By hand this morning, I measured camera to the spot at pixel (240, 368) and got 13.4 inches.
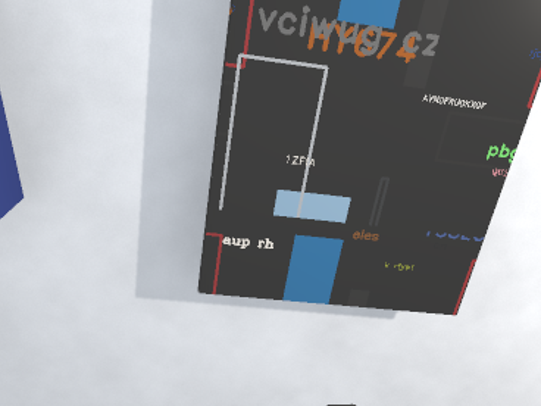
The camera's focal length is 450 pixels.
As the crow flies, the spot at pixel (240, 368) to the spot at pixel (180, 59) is 8.9 inches.
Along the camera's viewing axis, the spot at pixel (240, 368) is 13.4 inches out.
